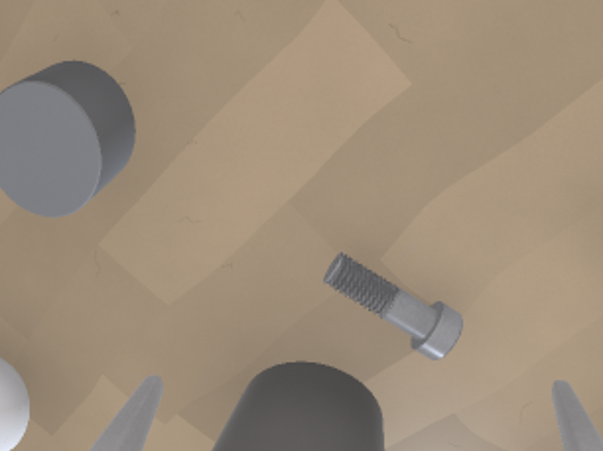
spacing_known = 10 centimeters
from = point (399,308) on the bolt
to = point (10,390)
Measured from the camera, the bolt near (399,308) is 12 centimeters away.
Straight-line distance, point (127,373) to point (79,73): 8 centimeters.
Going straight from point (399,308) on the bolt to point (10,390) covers 10 centimeters.
